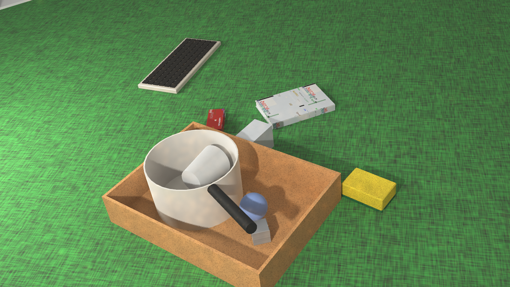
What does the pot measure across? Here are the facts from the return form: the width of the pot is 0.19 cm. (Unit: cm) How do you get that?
0.19 cm can't be right, so I'll go by the picture.
Depth ≈ 113.4 cm
Endpoints: (153, 198), (241, 176)
Apparent span = √((241 − 153)² + (198 − 176)²) = 91 px
Focal length ≈ 550 px
Real span = depth × apparent span ÷ focal length = 113.4 × 91 ÷ 550 = 18.8 cm
